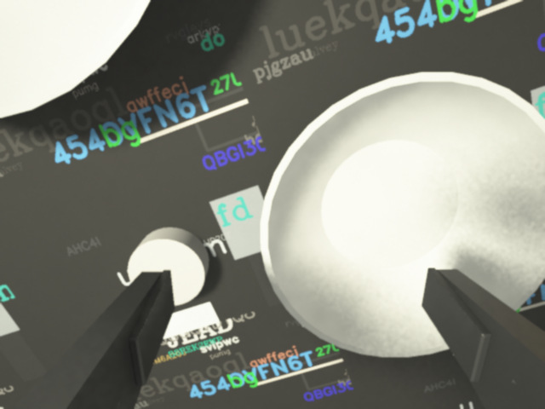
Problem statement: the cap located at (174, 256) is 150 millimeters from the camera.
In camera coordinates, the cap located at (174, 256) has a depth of 150 millimeters.
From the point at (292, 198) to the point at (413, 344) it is 78 millimeters.
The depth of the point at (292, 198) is 138 millimeters.
